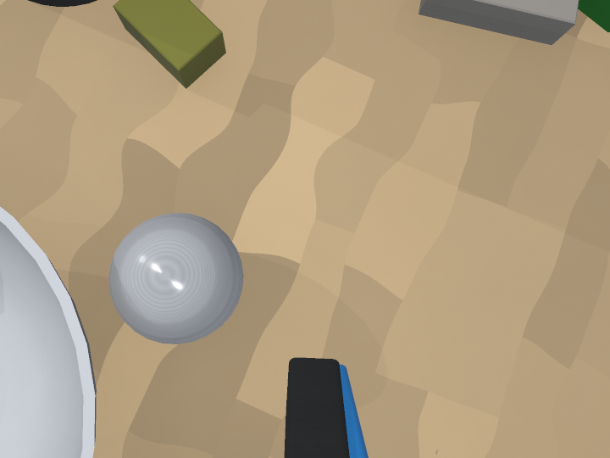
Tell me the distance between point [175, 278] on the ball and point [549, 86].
17cm
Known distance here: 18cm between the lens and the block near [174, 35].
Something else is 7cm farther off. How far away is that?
25cm
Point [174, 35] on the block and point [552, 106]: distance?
15cm
